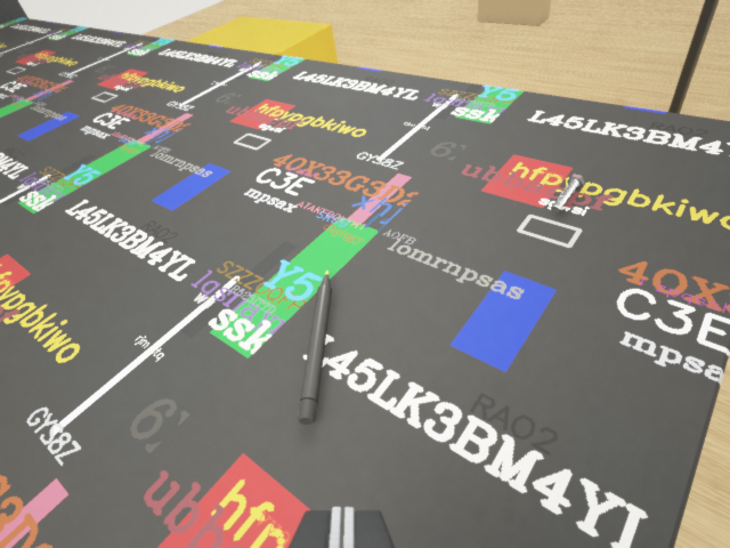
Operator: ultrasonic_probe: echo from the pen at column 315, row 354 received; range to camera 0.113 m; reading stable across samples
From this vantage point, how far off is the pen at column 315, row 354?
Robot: 0.113 m
